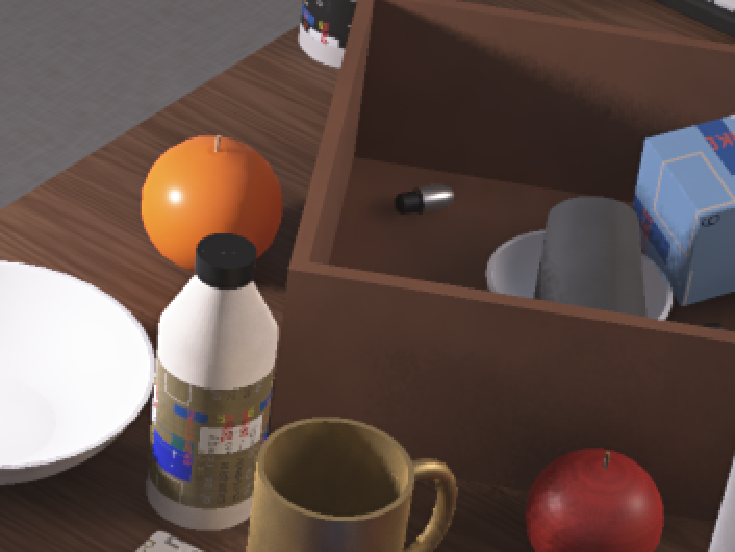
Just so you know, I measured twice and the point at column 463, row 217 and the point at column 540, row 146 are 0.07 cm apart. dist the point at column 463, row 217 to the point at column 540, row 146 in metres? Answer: I think there's been a mix-up: it looks like 0.07 metres, not 0.07 cm.
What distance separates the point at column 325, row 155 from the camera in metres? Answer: 1.43 metres
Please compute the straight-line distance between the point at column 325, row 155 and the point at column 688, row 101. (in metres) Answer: 0.27 metres
